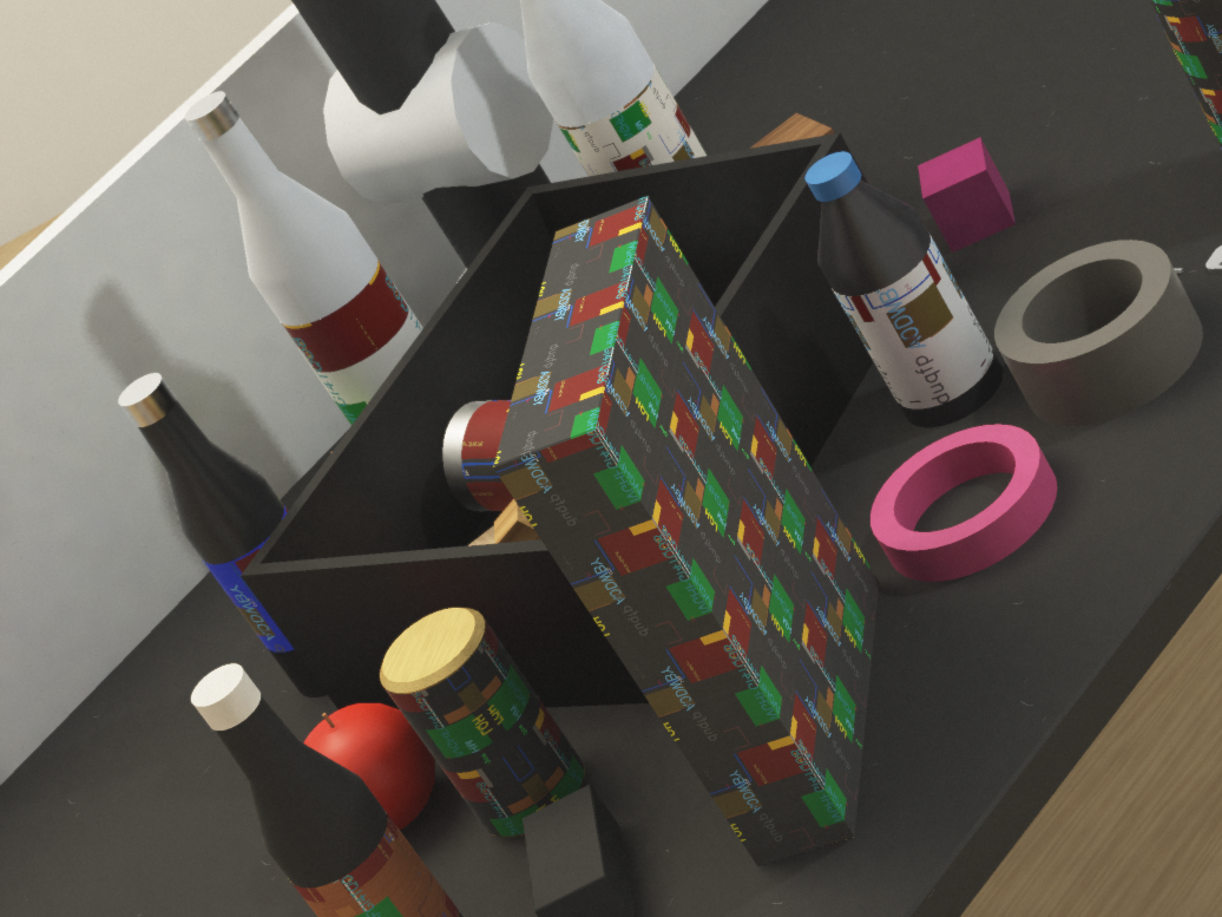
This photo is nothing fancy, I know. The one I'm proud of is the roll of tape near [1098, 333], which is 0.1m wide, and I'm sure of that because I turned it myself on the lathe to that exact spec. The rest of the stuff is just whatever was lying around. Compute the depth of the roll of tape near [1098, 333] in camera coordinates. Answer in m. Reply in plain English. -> It's 1.68m away.
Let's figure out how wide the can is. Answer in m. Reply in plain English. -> 0.06m wide.
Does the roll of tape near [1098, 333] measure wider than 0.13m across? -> no
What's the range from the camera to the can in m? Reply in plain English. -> Depth: 1.61m.
